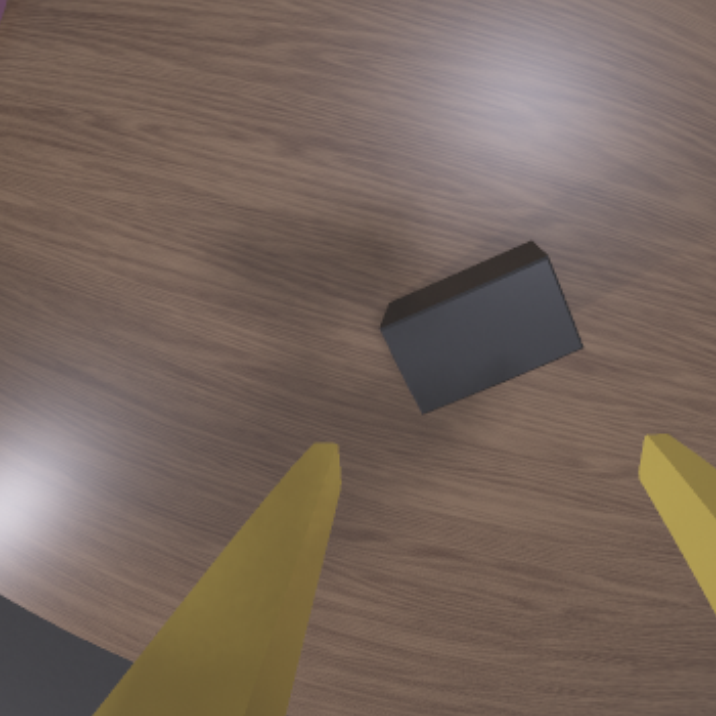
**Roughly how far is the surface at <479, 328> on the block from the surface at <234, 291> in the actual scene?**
~12.8 cm

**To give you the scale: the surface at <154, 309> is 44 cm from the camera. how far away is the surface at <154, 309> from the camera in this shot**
From what you told me, 44 cm.

